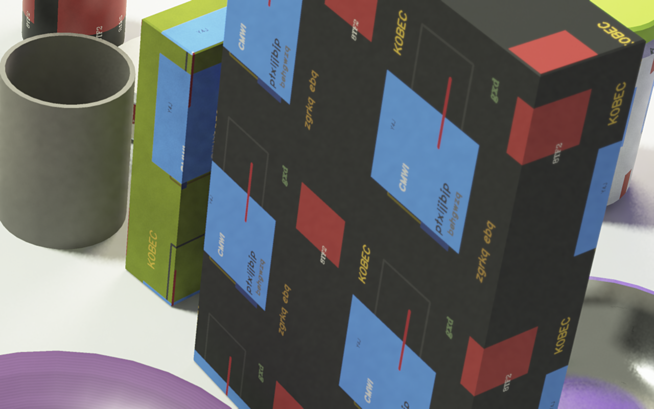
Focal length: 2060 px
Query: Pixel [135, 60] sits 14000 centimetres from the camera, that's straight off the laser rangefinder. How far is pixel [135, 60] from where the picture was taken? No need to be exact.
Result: I think there's been a mix-up: it looks like 126 centimetres, not 14000 centimetres.
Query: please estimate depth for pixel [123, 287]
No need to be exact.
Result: 114 centimetres
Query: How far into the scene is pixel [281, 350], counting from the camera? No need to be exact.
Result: 102 centimetres
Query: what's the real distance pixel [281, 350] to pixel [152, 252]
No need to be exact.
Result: 14 centimetres
